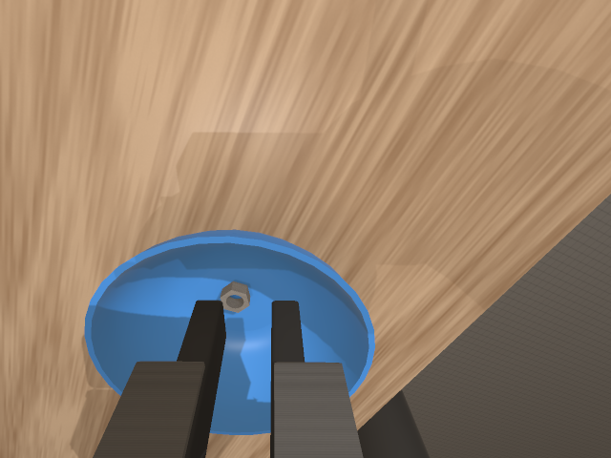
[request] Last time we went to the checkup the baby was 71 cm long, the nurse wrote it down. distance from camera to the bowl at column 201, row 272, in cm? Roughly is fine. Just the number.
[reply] 17
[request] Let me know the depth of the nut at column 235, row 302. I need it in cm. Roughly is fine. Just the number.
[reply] 17
